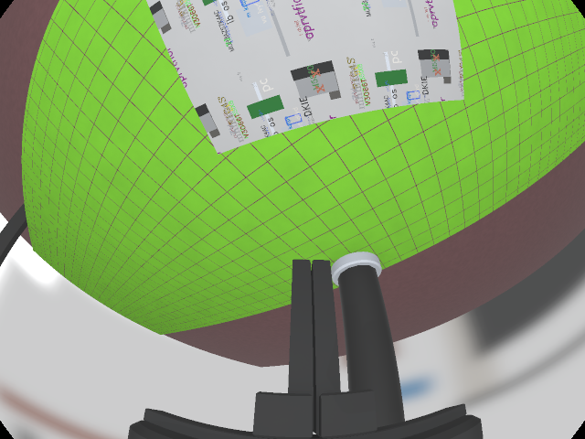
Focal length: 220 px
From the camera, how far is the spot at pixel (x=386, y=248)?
34.6 cm

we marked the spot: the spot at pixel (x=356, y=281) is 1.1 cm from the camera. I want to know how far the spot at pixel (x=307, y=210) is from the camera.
29.2 cm

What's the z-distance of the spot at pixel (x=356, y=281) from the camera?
About 32.4 cm, going by the photo. Is 1.1 cm a typo?

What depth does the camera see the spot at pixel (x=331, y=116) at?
20.6 cm

